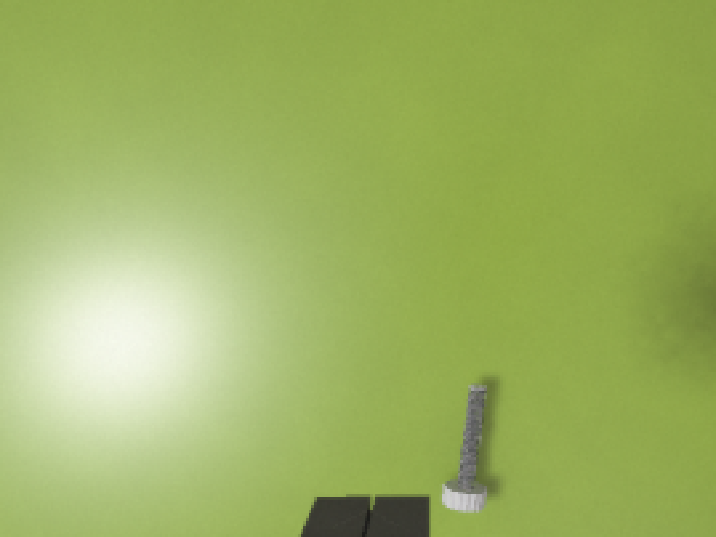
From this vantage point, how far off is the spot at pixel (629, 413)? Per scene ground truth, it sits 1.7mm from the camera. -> It looks closer to 237mm, so I'd double-check that 1.7mm.
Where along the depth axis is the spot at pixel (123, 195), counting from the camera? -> 250mm
